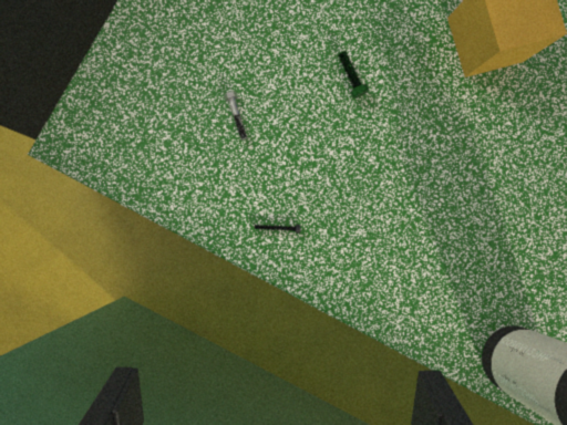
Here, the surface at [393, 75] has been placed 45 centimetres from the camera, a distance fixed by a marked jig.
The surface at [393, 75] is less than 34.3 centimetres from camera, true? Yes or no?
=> No
